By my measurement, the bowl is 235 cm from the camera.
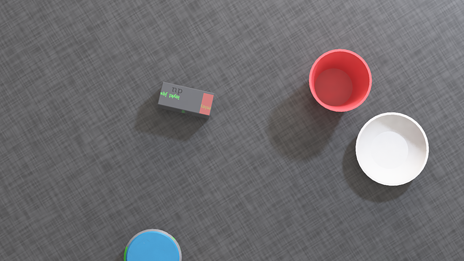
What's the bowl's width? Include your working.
Distance: about 235.0 cm (given)
Opposite edges: (366, 123), (418, 174)
Apparent span = sqrt((418 - 366)^2 + (174 - 123)^2) = 73 px
Focal length: about 1410 px
Actual span = distance * apparent span / focal length = 235.0 * 73 / 1410 = 12.2 cm
